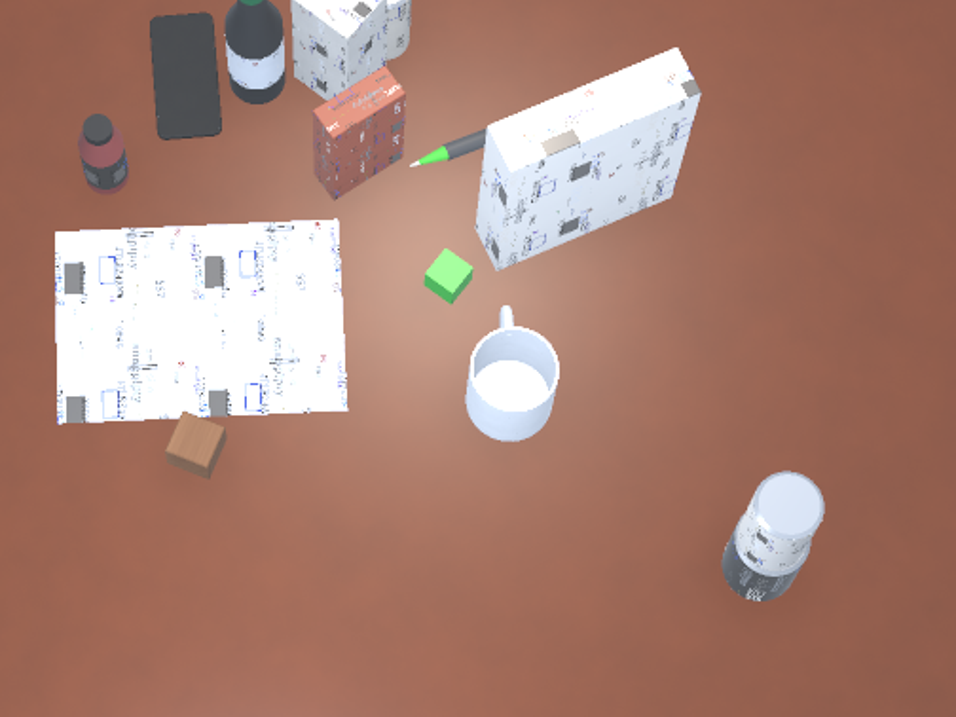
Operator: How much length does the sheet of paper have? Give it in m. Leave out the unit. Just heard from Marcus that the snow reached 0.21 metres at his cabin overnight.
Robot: 0.29
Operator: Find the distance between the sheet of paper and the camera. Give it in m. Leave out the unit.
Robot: 3.01
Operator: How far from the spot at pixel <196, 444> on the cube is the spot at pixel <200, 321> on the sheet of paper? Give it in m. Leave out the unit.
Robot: 0.15
